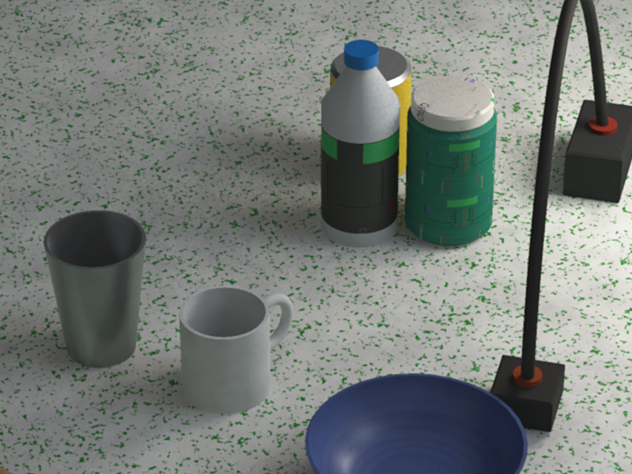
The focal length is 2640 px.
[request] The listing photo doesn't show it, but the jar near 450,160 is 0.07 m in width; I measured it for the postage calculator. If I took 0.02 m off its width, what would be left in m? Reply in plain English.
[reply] It works out to 0.05 m.
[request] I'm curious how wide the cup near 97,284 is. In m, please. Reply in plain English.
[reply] 0.06 m
